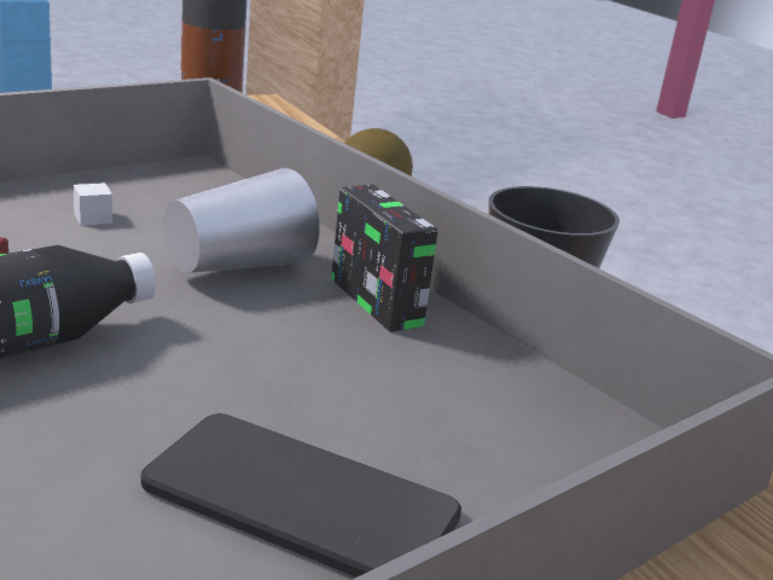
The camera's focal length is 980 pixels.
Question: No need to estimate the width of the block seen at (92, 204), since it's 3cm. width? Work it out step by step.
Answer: True size ≈ 3.0 cm (your figure)
There's nothing to calculate: the width is 3.0 cm.
